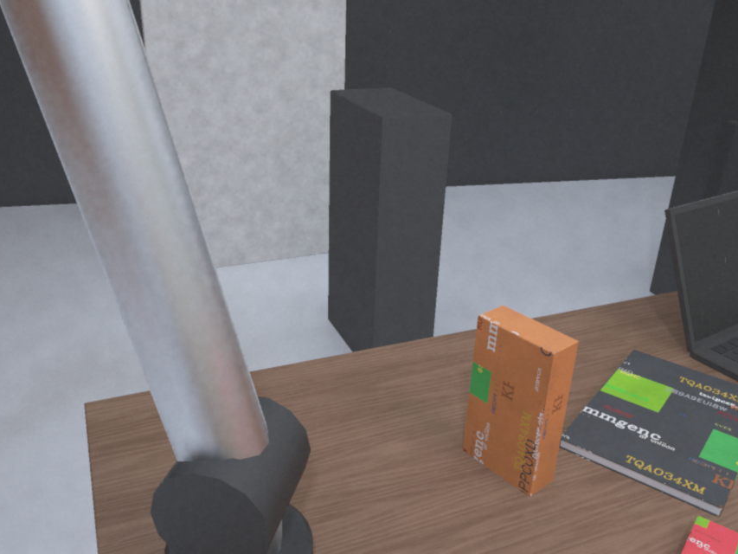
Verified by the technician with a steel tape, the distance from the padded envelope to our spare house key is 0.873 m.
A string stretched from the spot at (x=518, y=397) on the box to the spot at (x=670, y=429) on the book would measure 0.227 m.
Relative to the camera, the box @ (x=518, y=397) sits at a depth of 0.667 m.
